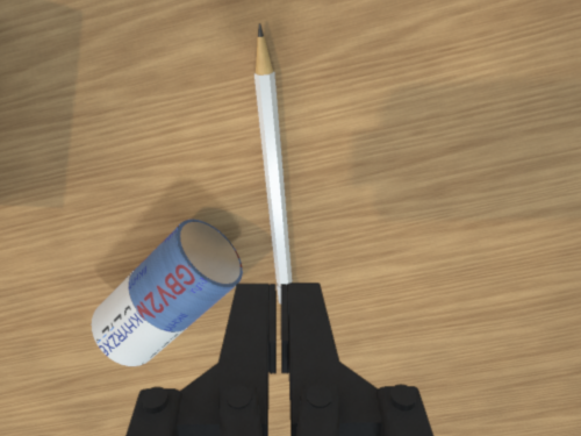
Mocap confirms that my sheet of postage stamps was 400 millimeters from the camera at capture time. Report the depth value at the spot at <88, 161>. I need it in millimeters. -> 179
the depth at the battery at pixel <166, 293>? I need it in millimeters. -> 177
